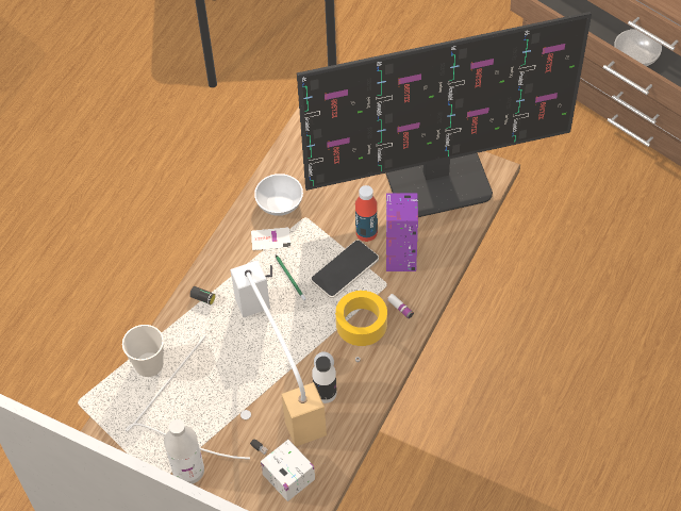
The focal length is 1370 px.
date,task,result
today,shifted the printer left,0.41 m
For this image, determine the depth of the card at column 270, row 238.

3.08 m.

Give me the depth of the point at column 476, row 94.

2.93 m.

